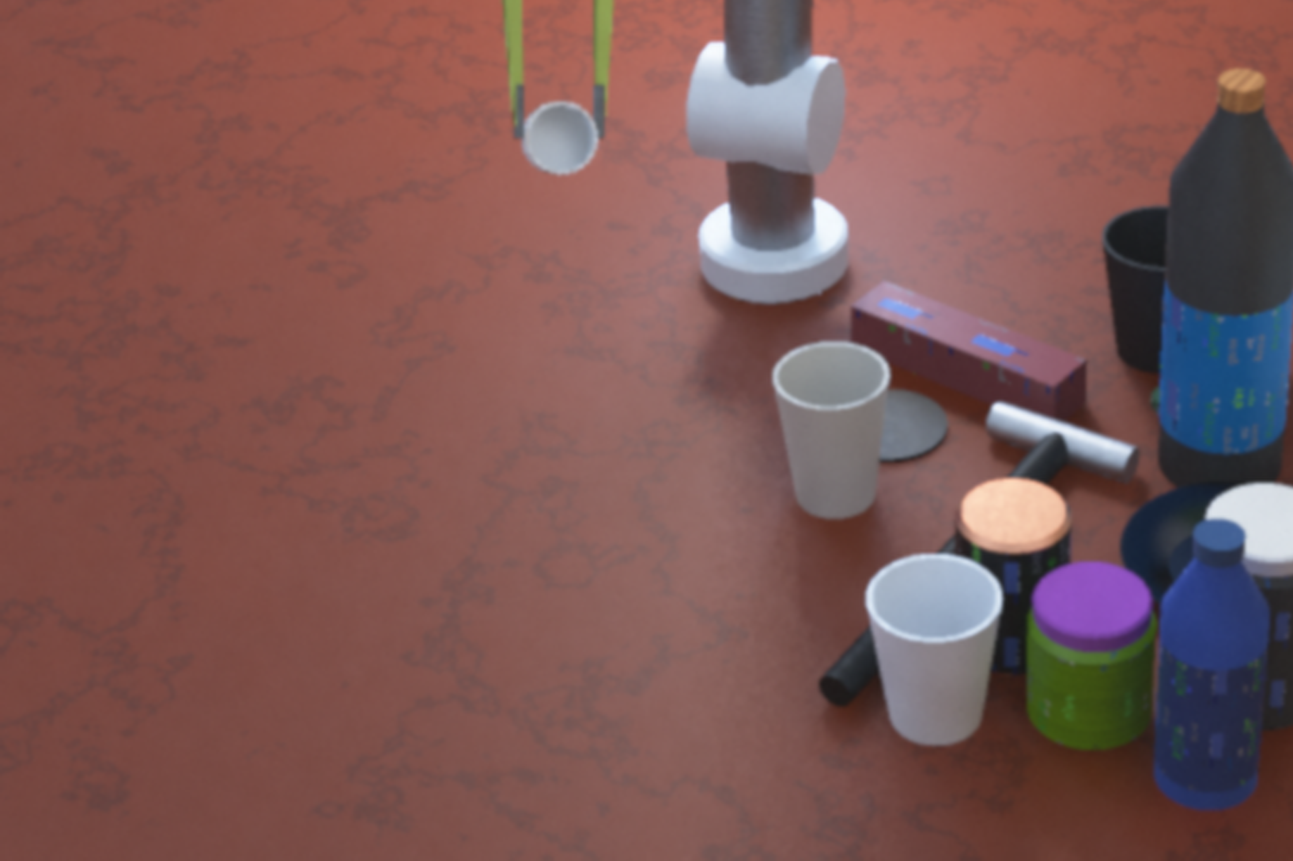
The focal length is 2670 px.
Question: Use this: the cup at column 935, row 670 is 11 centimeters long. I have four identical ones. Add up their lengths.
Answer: 44 centimeters

